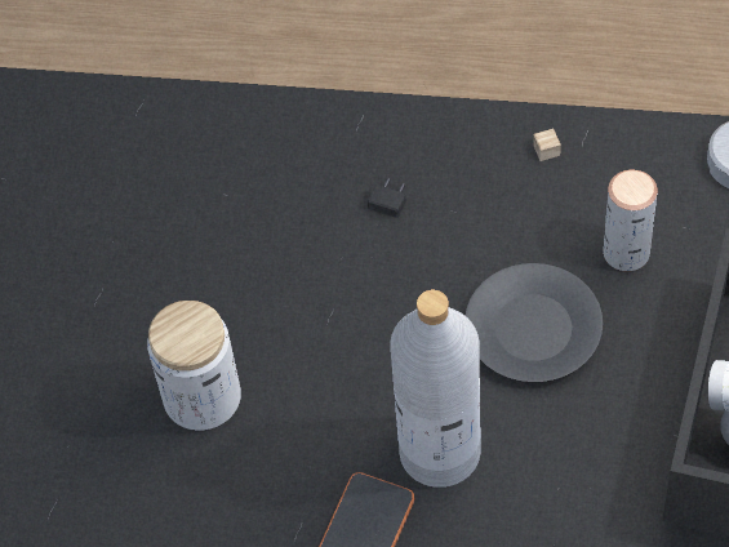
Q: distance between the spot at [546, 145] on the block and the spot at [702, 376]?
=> 0.4 metres
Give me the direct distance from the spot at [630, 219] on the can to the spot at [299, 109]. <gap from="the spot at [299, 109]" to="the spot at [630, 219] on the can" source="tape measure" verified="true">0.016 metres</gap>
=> It looks closer to 0.46 metres, so I'd double-check that 0.016 metres.
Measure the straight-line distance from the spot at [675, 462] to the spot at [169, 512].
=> 0.54 metres
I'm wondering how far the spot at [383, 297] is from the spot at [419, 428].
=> 0.27 metres
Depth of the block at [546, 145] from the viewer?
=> 2.42 metres
